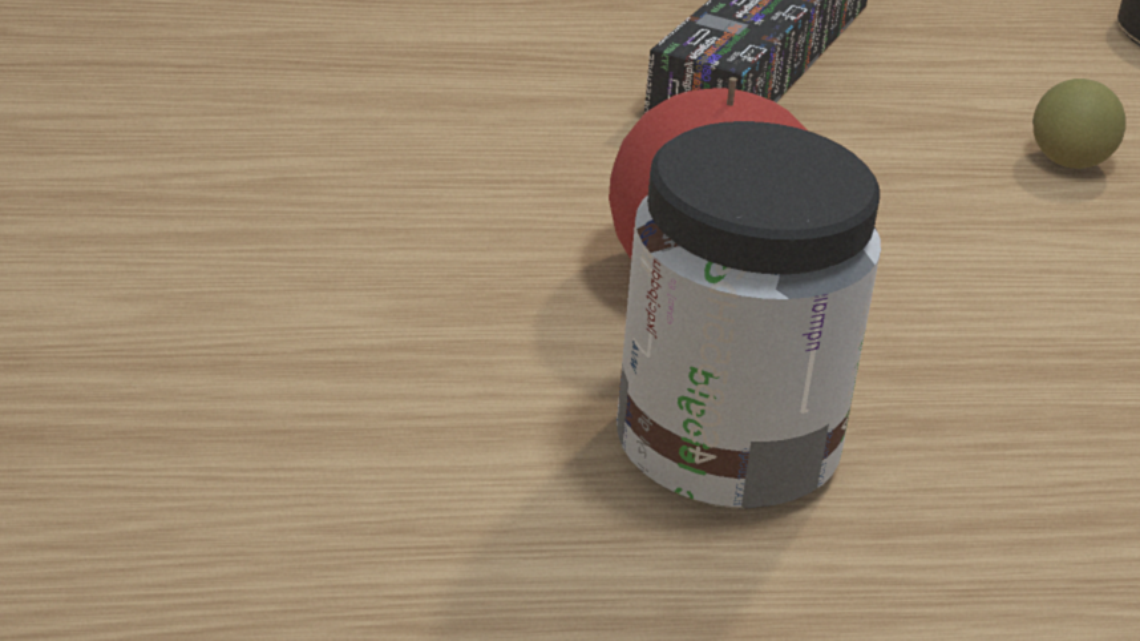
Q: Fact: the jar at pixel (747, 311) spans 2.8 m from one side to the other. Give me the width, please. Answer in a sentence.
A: I think there's been a mix-up: it looks like 2.8 inches, not 2.8 m.
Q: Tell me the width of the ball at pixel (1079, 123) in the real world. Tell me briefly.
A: 1.5 inches, roughly.
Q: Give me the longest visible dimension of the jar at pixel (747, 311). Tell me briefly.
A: About 4.7 inches.
